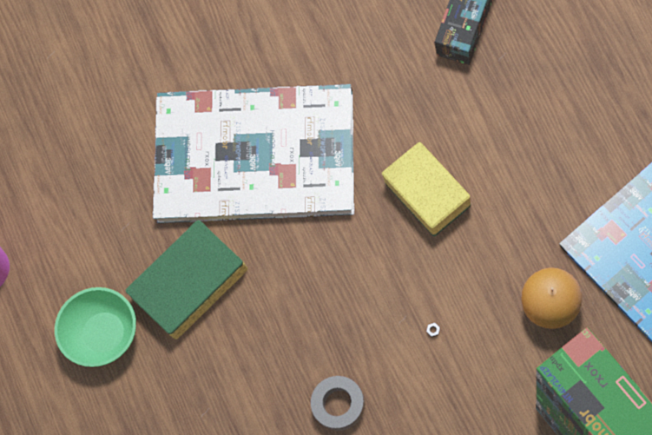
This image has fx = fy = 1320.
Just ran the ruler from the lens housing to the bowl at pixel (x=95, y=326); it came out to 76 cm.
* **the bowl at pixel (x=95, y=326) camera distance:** 76 cm
